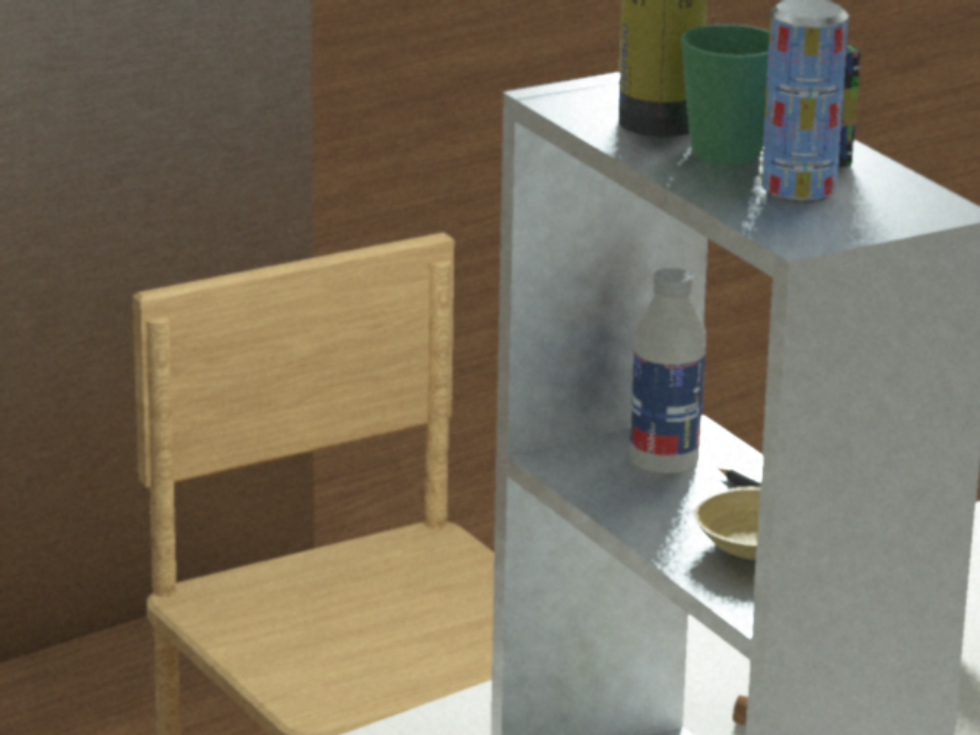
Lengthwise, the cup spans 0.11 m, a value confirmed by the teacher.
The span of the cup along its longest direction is 0.11 m.
